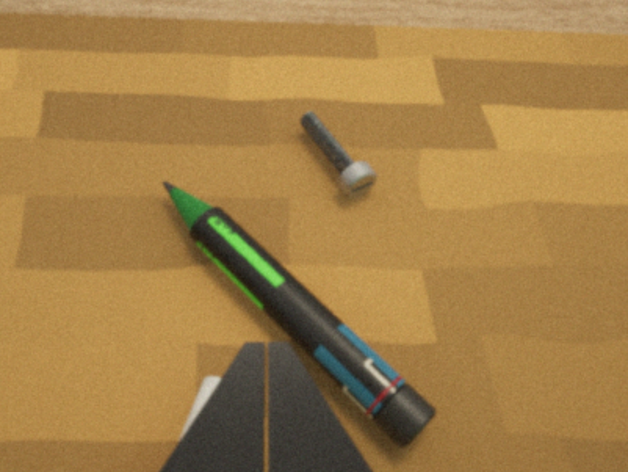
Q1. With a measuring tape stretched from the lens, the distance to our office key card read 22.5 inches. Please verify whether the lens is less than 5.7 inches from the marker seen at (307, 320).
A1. no

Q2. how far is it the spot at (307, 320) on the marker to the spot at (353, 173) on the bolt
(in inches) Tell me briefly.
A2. Just about 2.7 inches.

